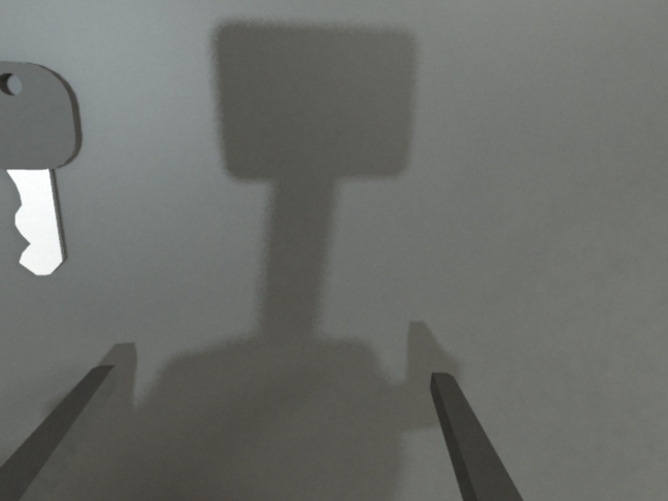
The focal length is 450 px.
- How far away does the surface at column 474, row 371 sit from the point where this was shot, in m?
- 0.144 metres.
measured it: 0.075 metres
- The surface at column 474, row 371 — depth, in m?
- 0.075 metres.
